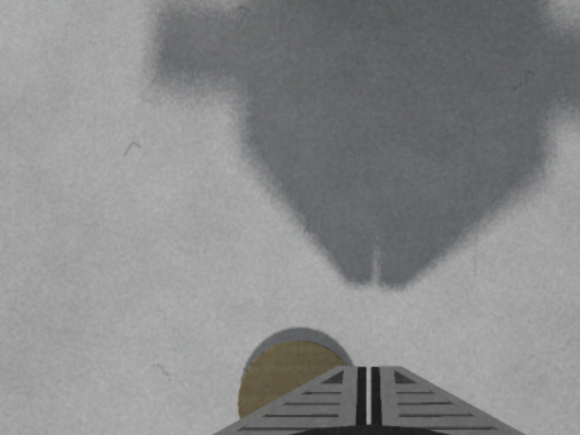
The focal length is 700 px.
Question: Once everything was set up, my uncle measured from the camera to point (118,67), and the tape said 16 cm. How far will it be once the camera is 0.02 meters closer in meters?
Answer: 0.14 meters

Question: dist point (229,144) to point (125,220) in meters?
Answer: 0.027 meters

